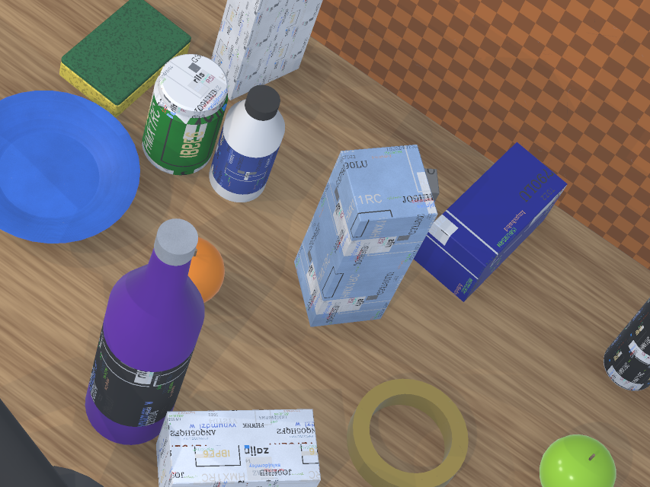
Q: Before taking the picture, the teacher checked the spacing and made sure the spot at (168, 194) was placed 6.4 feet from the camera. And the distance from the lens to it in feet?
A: 6.4
